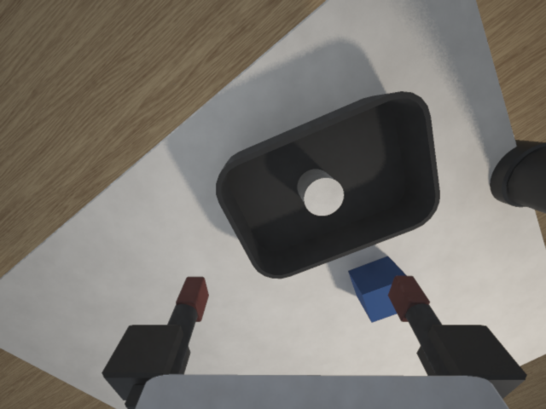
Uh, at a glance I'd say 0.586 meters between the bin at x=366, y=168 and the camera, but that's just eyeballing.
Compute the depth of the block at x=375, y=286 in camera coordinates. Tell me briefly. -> Roughly 0.319 meters.
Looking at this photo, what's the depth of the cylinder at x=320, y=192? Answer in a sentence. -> It's 0.259 meters away.
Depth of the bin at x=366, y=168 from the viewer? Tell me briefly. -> Maybe 0.301 meters.
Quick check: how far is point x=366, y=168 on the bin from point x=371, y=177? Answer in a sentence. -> My estimate is 0.016 meters.
